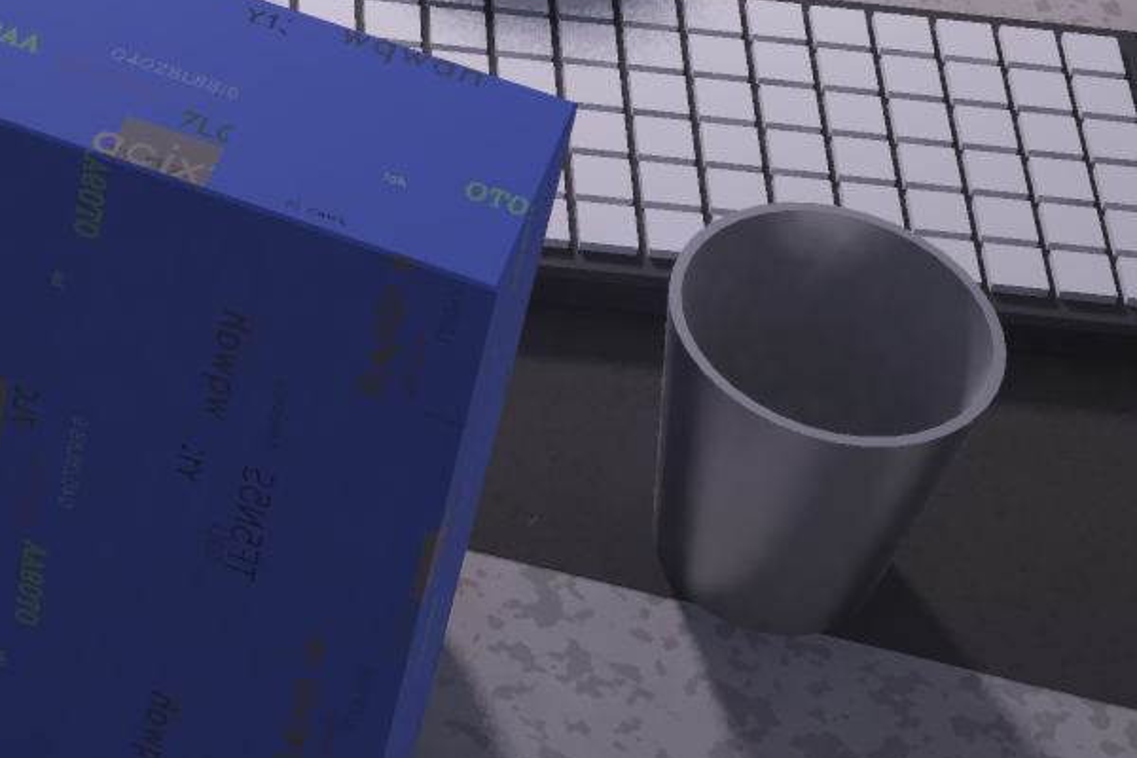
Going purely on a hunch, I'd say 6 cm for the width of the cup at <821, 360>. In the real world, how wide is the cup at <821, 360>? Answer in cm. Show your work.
Depth ≈ 97.7 cm
Endpoints: (662, 409), (970, 430)
Size in pixels = √((970 - 662)² + (430 - 409)²) = 309 px
Focal length ≈ 4040 px
Actual size = depth · size in pixels / focal length = 97.7 · 309 / 4040 = 7.5 cm
